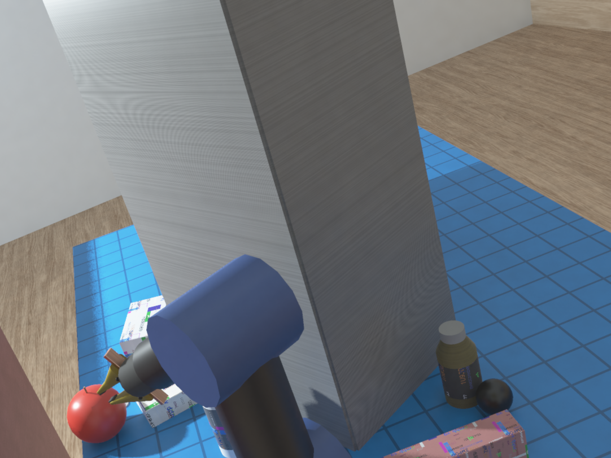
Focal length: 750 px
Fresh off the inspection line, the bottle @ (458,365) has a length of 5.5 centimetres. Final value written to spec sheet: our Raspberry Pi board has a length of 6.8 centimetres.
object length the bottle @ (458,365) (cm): 5.5
